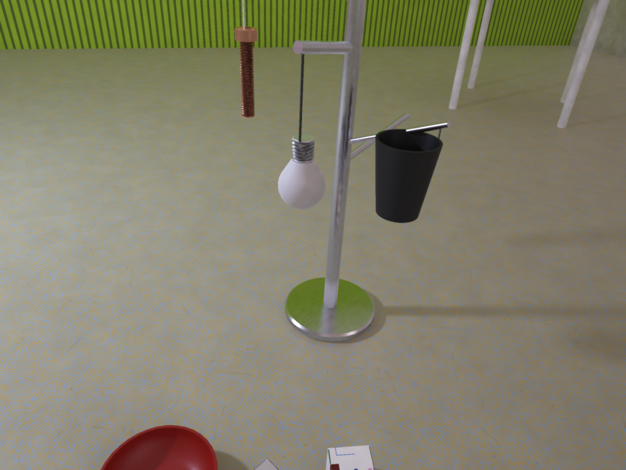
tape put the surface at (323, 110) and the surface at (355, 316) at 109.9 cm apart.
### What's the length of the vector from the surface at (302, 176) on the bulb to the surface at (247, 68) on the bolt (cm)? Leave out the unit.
22.6

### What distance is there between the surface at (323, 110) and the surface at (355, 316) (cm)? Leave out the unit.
109.9

